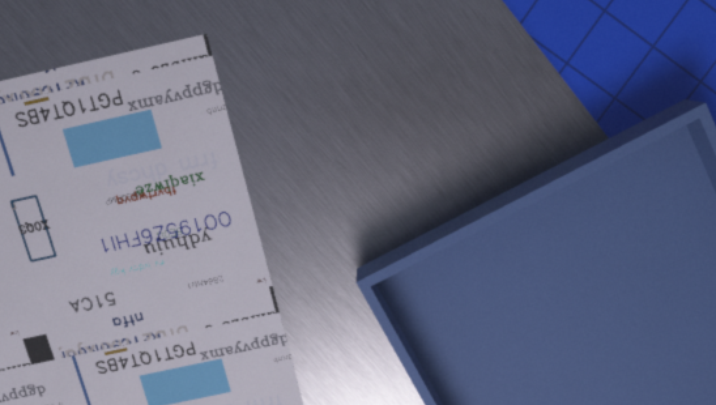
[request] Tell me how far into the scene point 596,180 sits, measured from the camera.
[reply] Roughly 35.9 cm.
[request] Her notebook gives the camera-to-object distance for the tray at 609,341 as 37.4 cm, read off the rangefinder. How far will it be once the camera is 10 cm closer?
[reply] 27.4 cm.
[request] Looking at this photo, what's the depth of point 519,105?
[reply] Roughly 35.7 cm.
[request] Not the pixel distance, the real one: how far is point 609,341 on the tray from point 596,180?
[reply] Roughly 8 cm.
